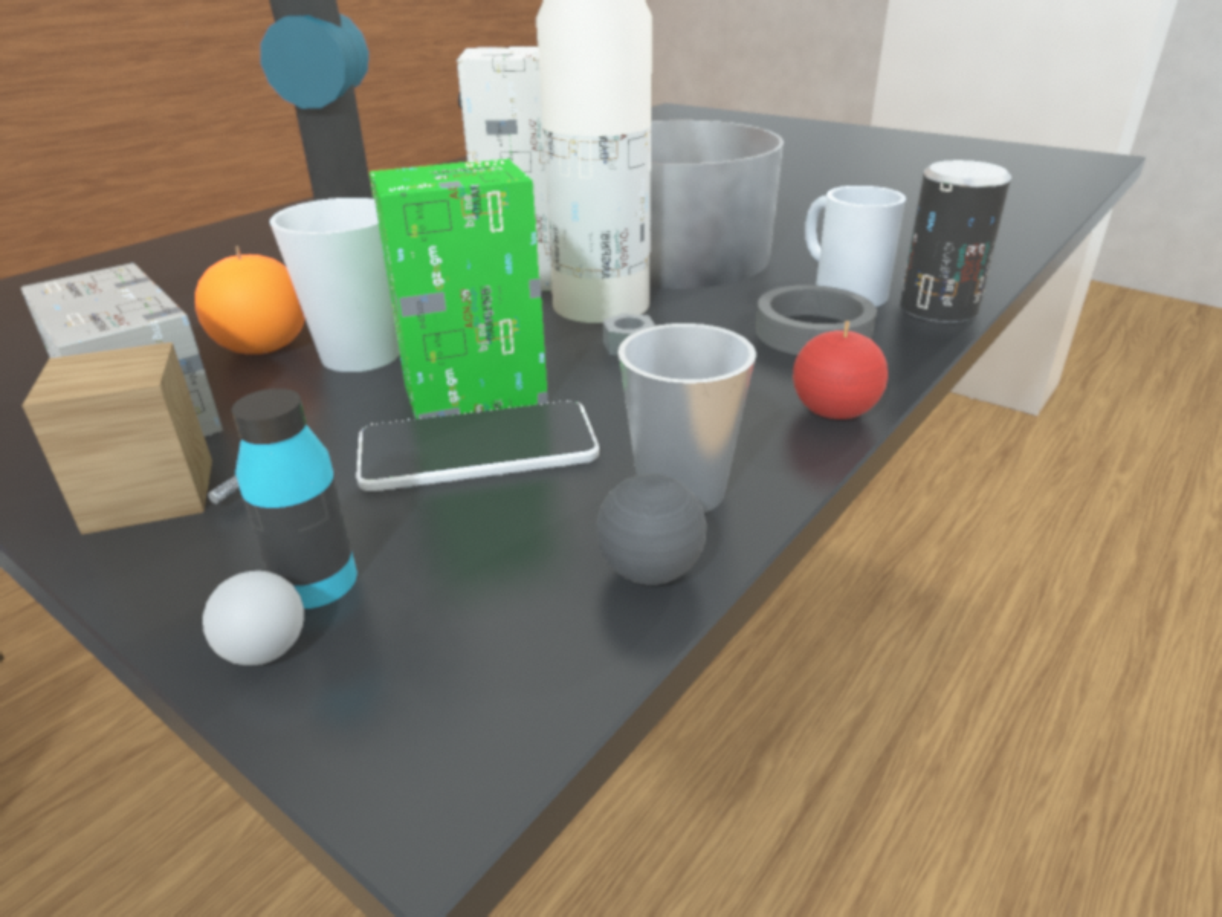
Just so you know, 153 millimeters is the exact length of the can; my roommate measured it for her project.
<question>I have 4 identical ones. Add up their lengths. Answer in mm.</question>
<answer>612 millimeters</answer>
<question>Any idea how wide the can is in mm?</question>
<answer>76 millimeters</answer>
